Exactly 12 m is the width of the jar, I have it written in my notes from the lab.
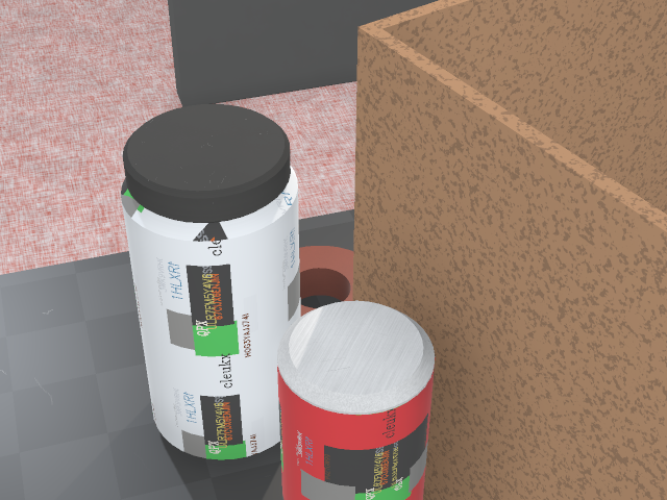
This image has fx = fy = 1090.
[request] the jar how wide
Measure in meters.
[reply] 12 m can't be right. It looks like about 0.068 m.
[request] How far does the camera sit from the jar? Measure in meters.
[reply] Approx. 0.421 m.
